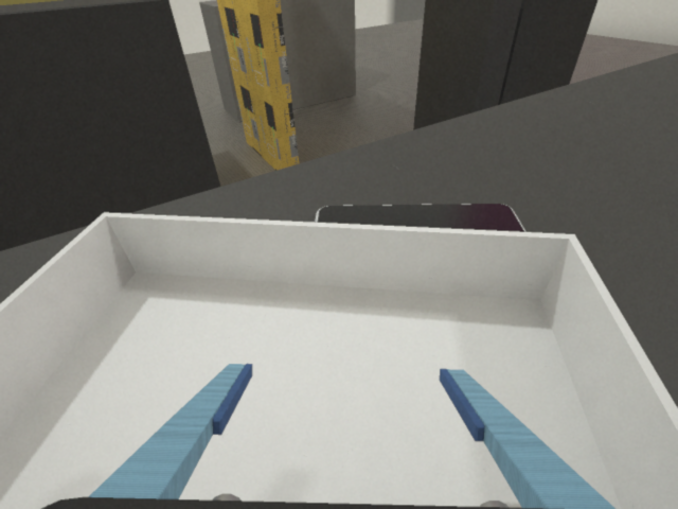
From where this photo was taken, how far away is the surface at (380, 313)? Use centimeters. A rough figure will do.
20

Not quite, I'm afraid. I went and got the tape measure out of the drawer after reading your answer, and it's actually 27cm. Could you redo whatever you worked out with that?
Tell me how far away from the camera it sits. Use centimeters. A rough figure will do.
27

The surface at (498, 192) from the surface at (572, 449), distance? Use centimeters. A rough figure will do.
28

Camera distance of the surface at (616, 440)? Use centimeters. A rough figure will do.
18

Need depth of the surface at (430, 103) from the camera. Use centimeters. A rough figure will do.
199

